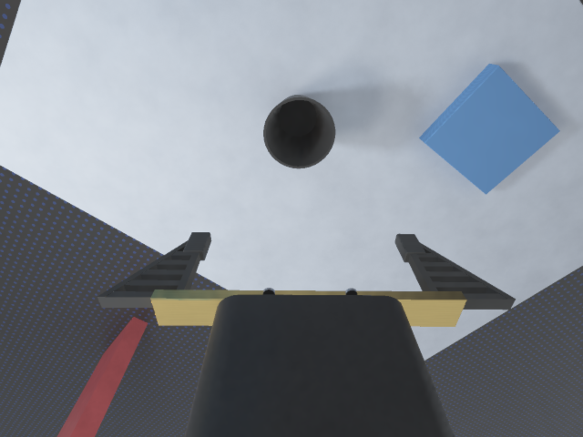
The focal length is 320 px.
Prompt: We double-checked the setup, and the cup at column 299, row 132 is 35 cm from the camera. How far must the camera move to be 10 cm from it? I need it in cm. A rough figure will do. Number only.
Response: 25

